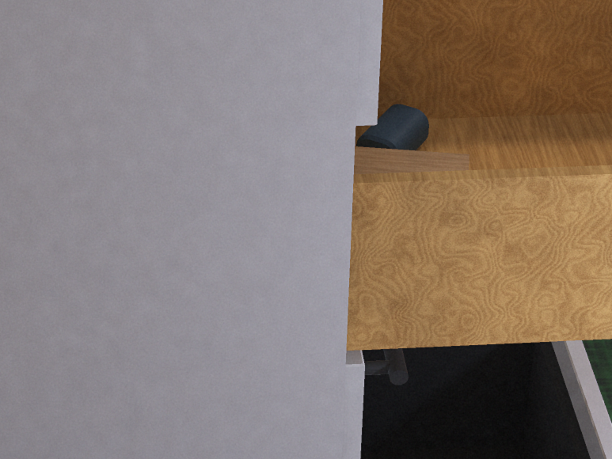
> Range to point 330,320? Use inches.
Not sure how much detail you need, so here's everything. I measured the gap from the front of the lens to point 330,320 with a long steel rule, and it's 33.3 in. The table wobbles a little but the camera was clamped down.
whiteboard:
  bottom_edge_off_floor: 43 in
33.3 in
